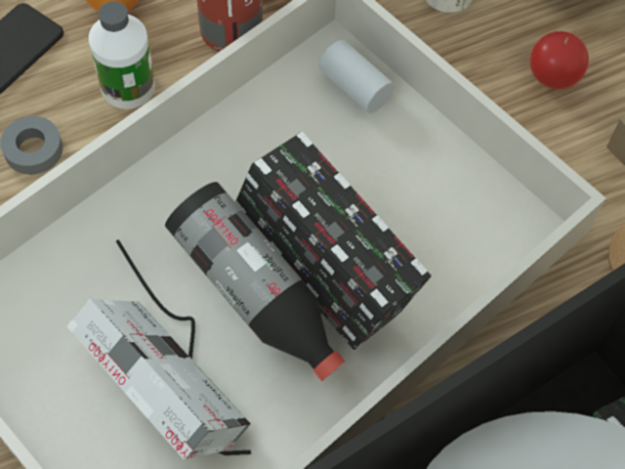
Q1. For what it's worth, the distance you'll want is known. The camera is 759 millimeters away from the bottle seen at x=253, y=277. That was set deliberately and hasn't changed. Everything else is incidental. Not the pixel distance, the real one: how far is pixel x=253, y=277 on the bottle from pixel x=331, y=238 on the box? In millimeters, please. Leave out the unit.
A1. 59

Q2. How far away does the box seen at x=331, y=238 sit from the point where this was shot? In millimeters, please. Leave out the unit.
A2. 758

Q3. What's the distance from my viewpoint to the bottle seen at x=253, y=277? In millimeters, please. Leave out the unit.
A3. 759

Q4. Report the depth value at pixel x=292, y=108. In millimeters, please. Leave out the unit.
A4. 924

